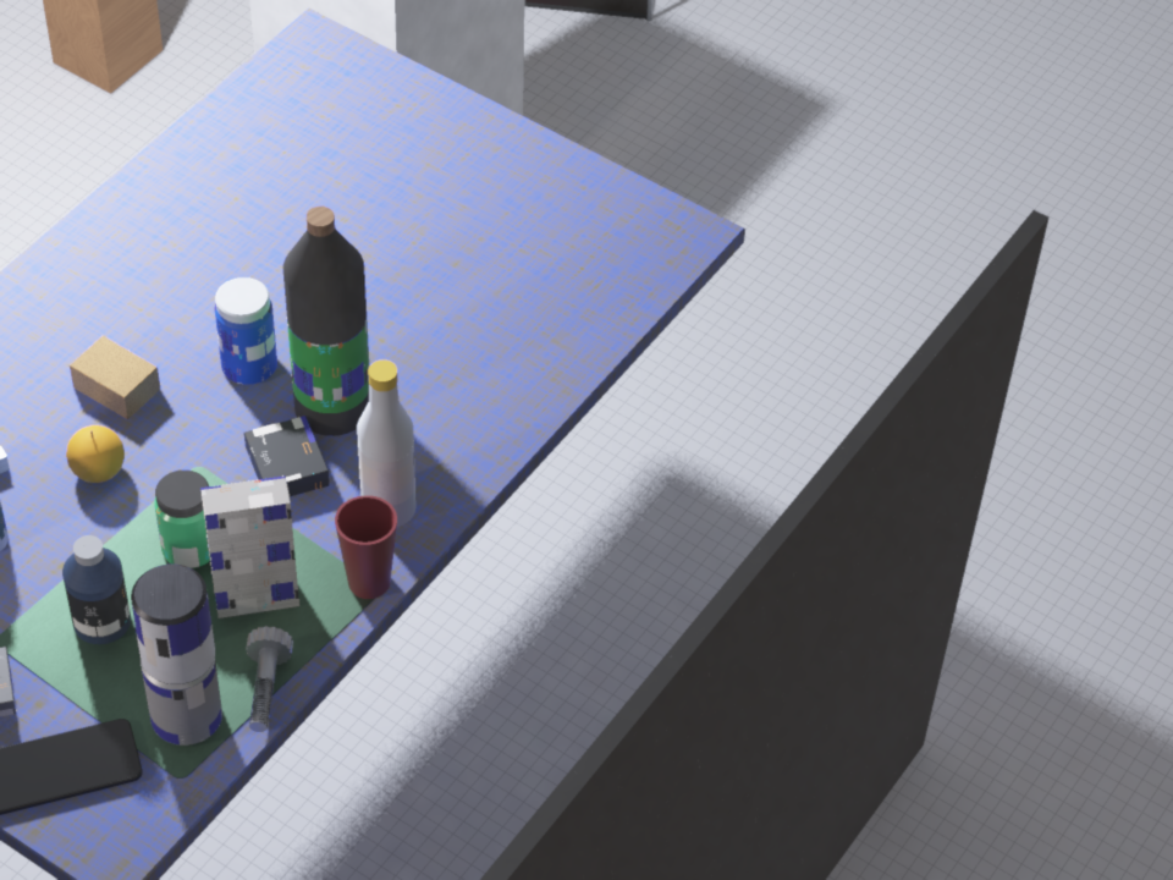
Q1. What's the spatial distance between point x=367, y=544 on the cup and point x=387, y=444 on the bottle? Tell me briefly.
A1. It's about 0.4 ft.

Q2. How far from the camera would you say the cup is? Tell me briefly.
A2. The cup sits about 9 ft away.

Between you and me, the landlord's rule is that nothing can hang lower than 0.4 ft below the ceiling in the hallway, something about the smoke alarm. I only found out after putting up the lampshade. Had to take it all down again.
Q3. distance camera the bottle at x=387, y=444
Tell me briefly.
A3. Estimated at 9.1 ft.

